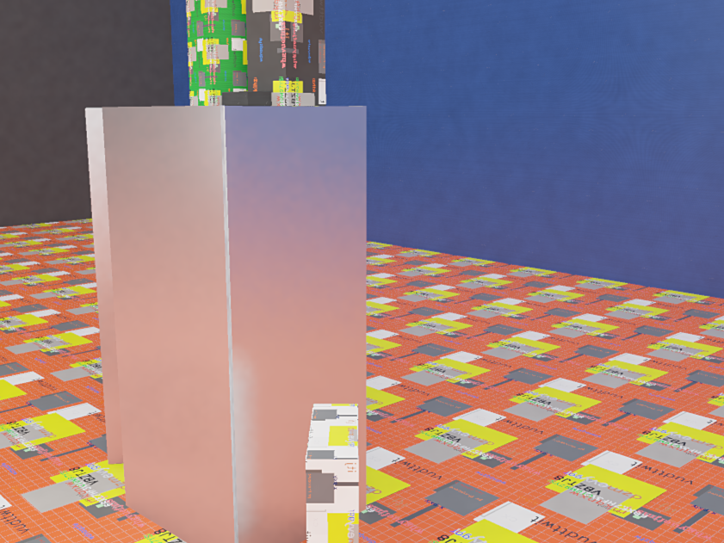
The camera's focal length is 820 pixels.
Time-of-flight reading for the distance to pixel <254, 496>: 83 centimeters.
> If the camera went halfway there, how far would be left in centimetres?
41.5 cm.
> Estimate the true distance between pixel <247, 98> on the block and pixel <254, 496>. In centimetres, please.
39.7 cm.
